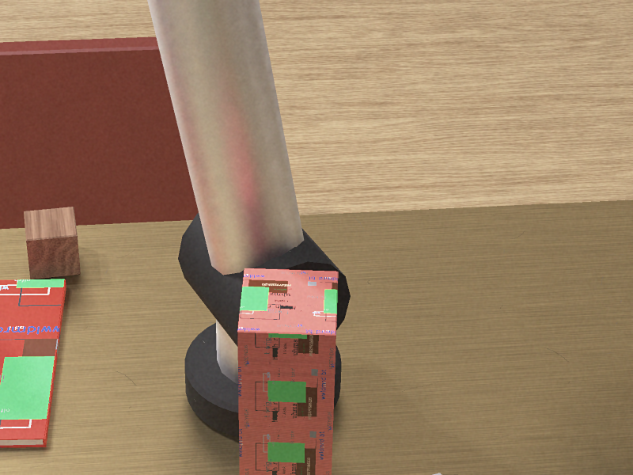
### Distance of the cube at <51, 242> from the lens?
It's about 1481 millimetres away.

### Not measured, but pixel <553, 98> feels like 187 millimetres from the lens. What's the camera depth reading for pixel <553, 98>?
Roughly 3455 millimetres from the viewpoint.

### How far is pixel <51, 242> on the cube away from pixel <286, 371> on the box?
Roughly 402 millimetres.

